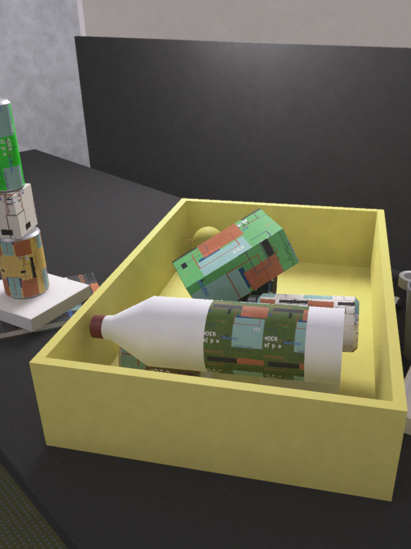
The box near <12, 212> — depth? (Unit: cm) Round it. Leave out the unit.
86

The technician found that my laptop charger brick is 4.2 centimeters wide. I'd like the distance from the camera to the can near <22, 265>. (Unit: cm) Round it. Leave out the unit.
90

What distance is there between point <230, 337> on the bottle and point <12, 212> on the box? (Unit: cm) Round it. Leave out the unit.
44

